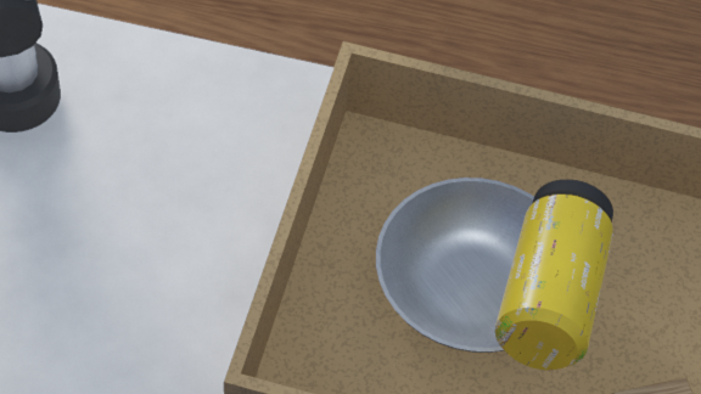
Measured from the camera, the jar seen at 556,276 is 111cm away.
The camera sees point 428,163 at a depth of 129cm.
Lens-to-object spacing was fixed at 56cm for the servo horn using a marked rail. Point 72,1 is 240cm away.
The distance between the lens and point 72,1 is 240cm.
